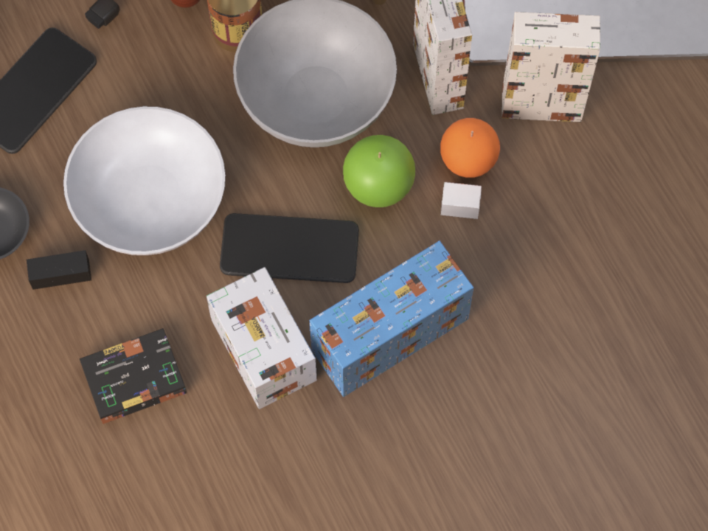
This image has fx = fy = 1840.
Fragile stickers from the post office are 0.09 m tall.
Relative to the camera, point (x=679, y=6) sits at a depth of 2.15 m.
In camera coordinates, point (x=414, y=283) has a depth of 1.93 m.
